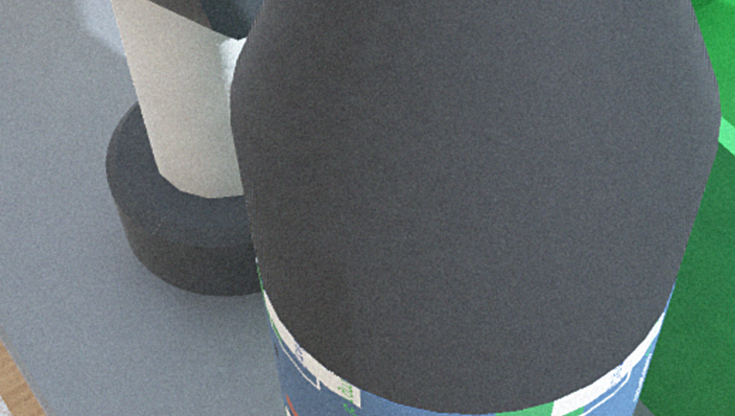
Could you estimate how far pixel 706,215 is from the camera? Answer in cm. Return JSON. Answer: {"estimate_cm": 28}
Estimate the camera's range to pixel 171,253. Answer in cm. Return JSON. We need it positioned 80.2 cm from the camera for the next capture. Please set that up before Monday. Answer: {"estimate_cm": 36.7}
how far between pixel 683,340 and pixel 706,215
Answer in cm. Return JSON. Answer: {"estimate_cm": 5.1}
